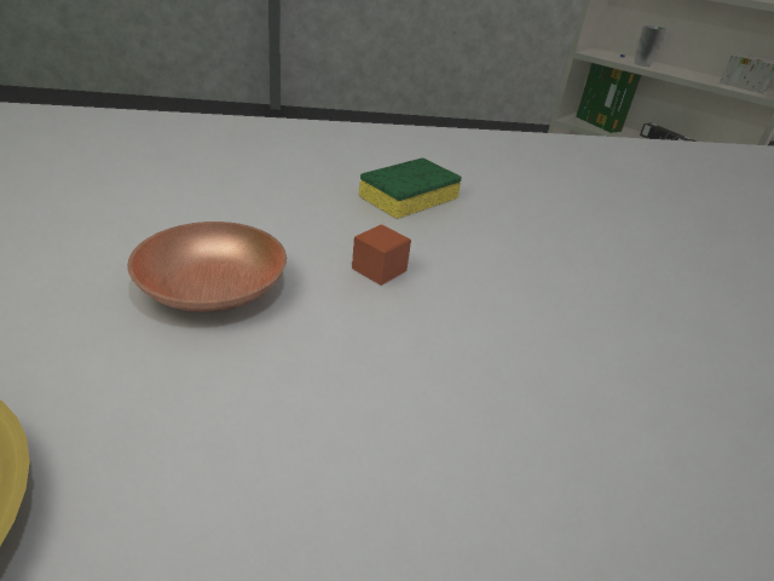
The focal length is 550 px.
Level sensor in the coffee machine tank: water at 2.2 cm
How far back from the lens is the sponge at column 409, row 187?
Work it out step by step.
Actual span ≈ 10.3 cm
Endpoints: (365, 199), (458, 175)
Apparent span = √((458 − 365)² + (199 − 175)²) = 96 px
Distance from the camera = focal length × actual span ÷ apparent span = 550 × 10.3 ÷ 96 = 59.0 cm
